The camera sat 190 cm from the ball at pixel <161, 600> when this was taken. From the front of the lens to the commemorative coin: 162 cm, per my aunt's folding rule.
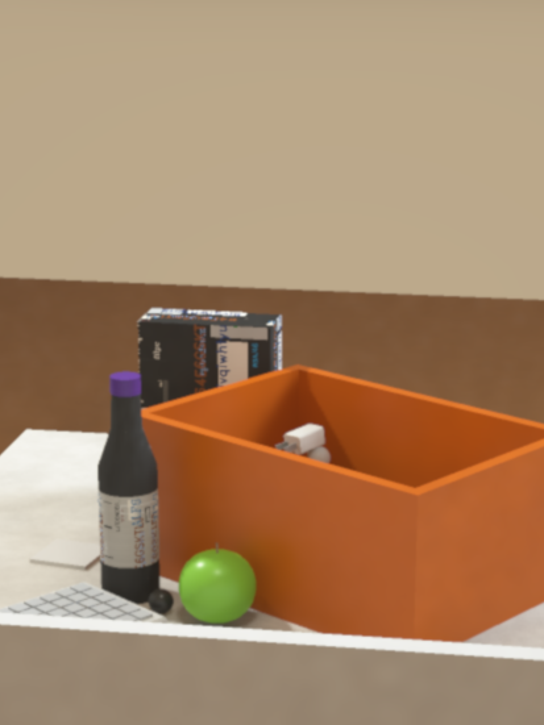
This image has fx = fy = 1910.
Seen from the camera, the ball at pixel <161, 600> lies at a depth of 190 cm.
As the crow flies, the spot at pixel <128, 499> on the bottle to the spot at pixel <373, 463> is 33 cm.
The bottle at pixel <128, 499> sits 191 cm from the camera.
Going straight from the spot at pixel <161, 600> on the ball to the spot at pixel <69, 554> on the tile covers 20 cm.
